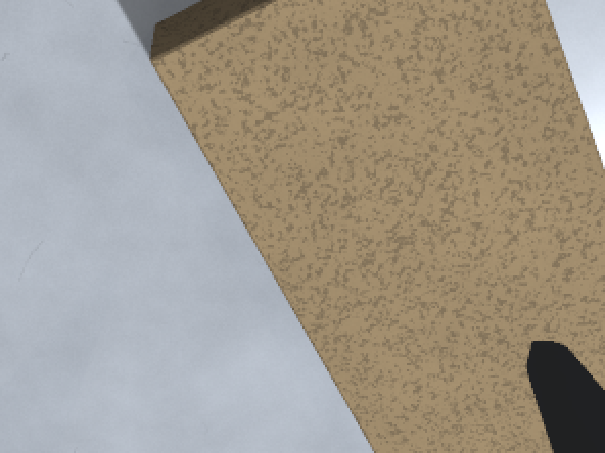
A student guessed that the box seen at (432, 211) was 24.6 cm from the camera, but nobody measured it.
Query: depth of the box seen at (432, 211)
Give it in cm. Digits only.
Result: 30.2
